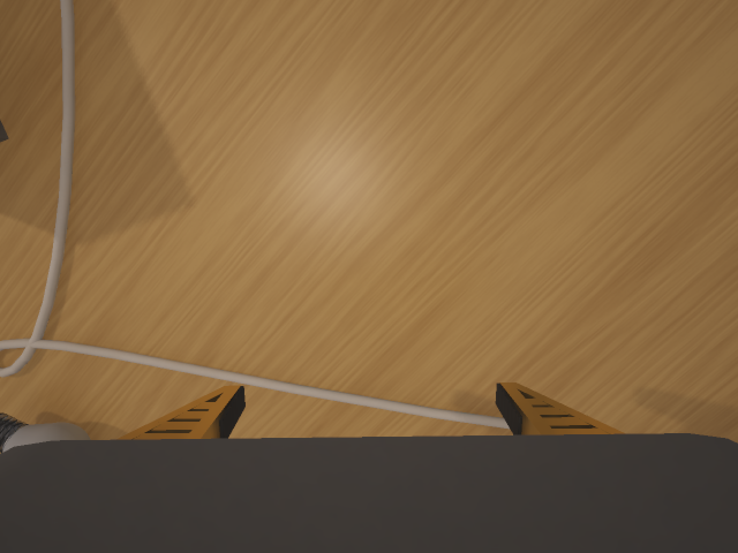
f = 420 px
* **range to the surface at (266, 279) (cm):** 15.1
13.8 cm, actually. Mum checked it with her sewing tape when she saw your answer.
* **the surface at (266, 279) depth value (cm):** 13.8
